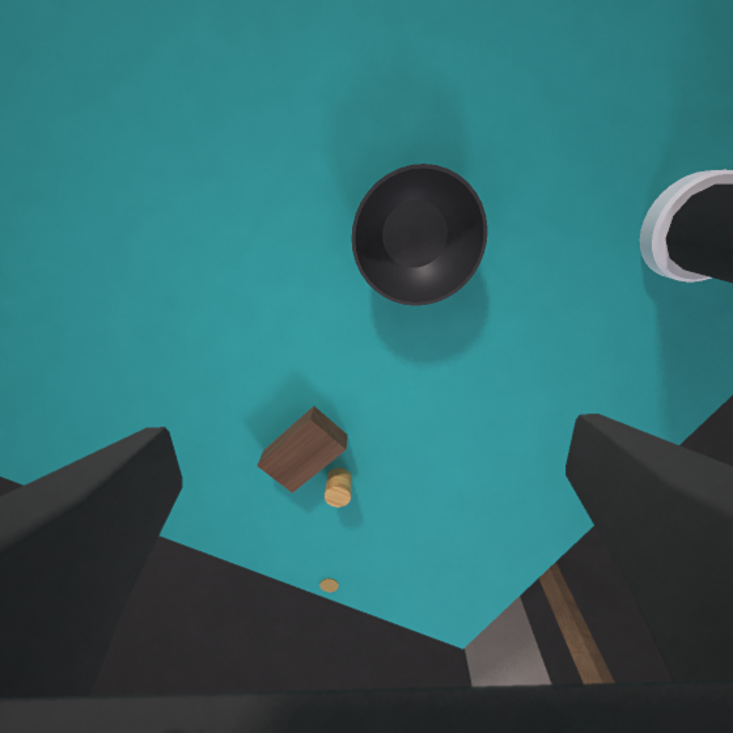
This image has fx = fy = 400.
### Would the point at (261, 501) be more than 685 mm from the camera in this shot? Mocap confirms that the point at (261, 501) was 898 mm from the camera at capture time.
Yes

